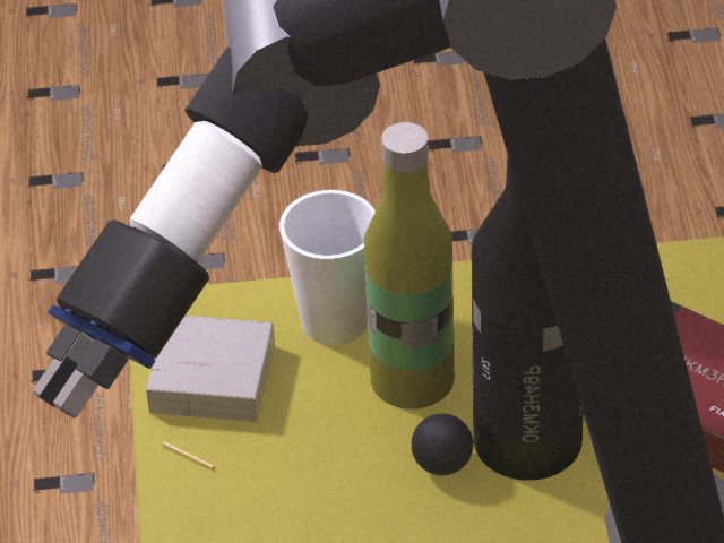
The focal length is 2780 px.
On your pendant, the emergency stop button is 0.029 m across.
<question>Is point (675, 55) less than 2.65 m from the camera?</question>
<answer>nope</answer>
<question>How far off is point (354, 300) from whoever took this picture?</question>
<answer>roughly 1.97 m</answer>
